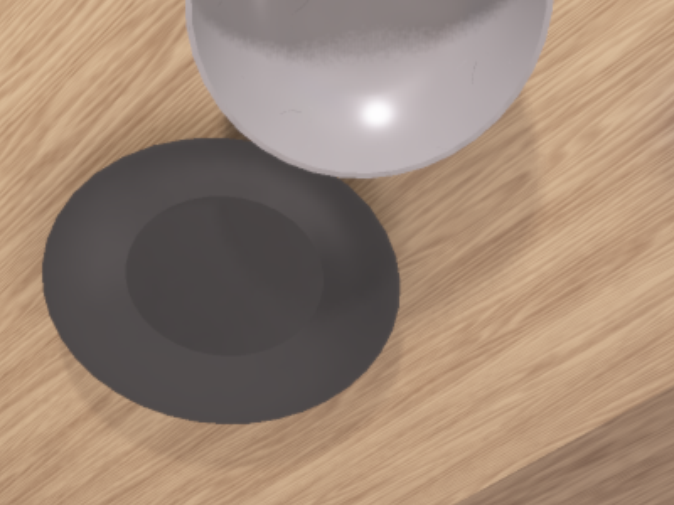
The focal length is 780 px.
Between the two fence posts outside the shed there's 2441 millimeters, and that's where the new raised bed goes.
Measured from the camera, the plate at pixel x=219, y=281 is 498 millimeters away.
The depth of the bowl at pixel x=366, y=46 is 415 millimeters.
